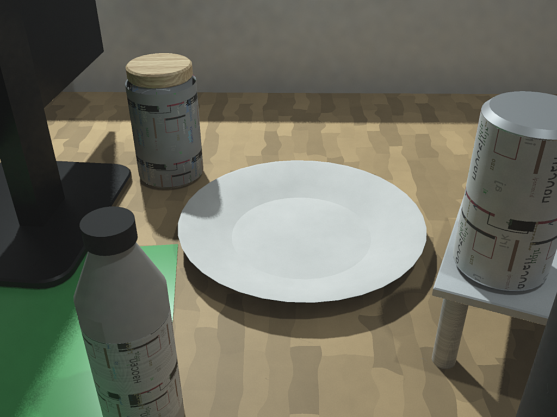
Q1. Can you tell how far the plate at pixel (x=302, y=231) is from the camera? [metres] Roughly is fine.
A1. About 0.61m

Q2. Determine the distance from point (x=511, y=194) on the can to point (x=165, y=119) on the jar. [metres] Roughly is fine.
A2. About 0.39m

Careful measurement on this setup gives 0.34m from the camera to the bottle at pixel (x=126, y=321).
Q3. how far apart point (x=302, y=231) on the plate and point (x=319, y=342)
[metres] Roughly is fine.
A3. About 0.15m

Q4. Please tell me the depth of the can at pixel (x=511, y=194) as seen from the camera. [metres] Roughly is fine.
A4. About 0.37m

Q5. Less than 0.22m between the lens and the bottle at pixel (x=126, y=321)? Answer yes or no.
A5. No

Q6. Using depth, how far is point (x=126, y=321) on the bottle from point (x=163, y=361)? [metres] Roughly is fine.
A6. About 0.05m

